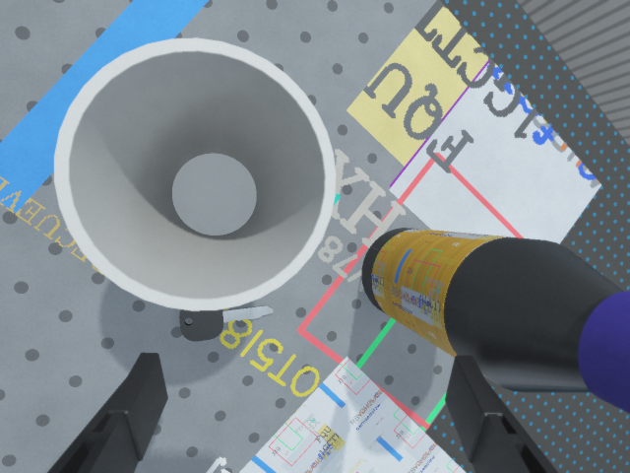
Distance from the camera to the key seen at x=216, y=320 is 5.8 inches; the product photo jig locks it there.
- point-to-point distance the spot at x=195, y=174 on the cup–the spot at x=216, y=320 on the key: 2.2 inches
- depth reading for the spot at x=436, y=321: 4.2 inches
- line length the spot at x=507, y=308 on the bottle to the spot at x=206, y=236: 4 inches
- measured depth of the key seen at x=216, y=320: 5.8 inches
